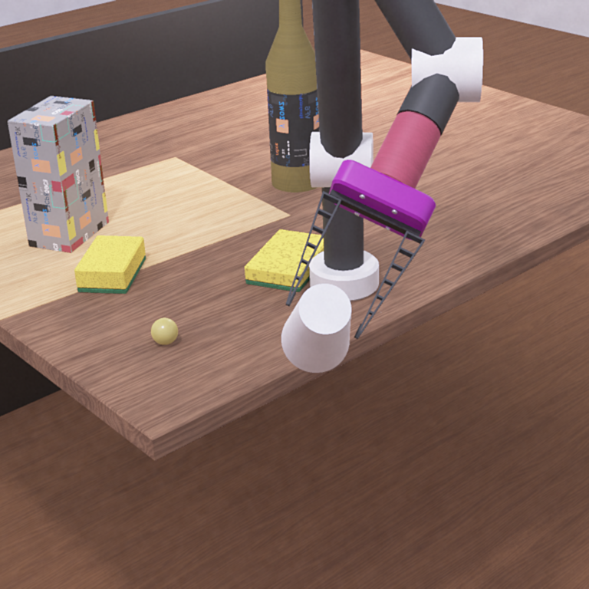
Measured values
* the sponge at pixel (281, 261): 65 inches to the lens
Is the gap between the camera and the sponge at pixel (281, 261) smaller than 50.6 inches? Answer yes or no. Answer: No
